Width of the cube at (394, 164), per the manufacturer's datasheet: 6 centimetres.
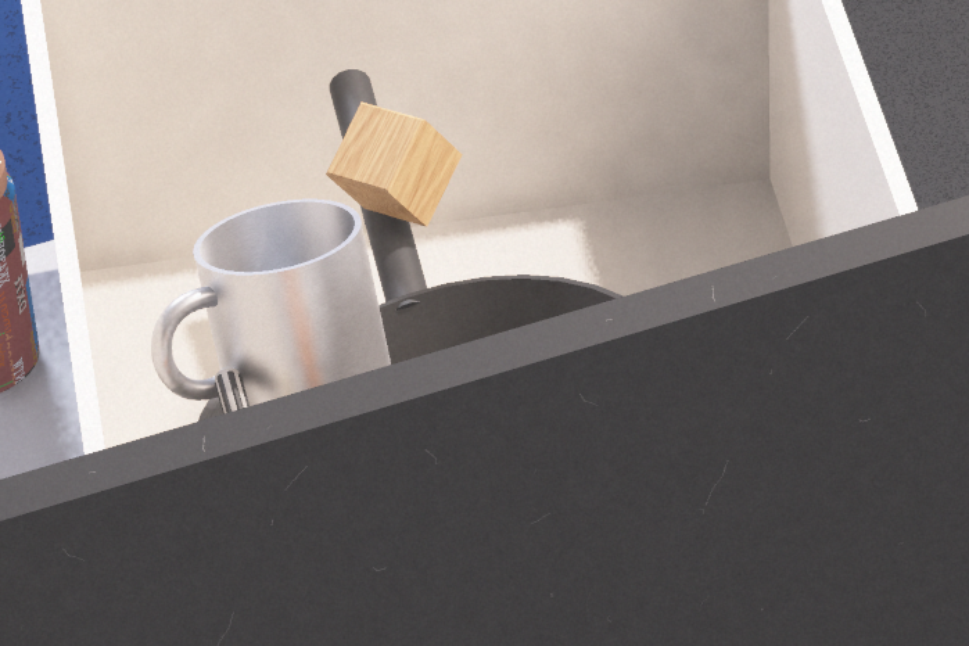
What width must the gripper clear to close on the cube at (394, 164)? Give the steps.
True size ≈ 6.0 cm (from the question)
So the width is 6.0 cm.
